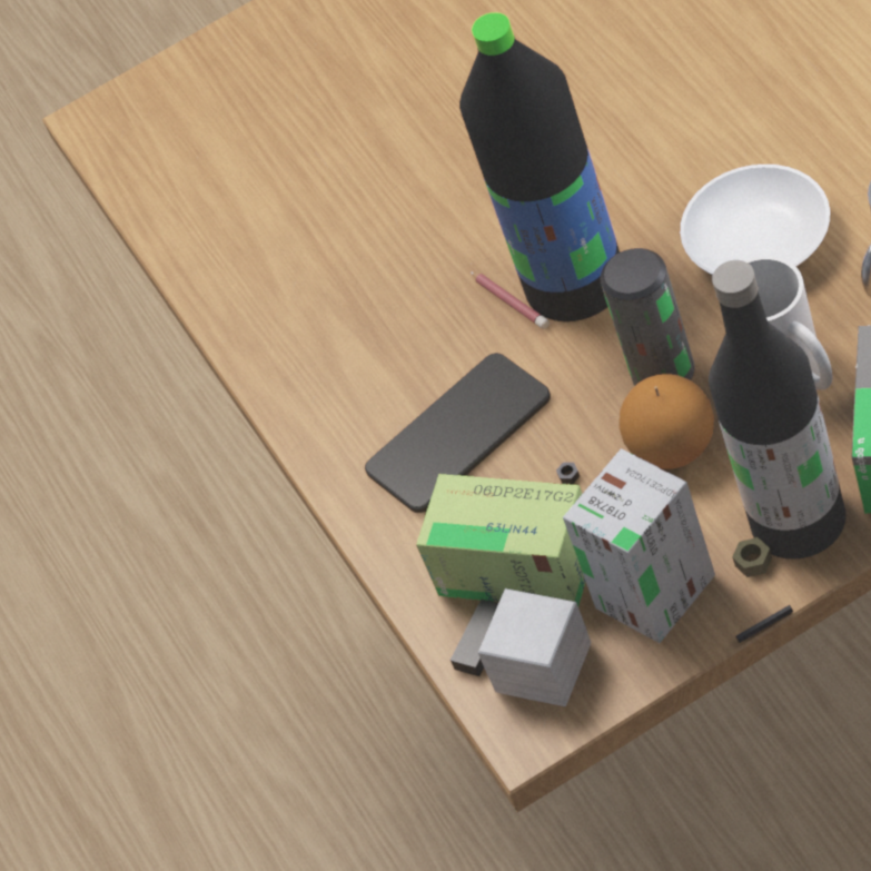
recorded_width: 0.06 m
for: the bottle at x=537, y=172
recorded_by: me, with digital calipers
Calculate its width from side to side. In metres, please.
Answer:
0.06 m
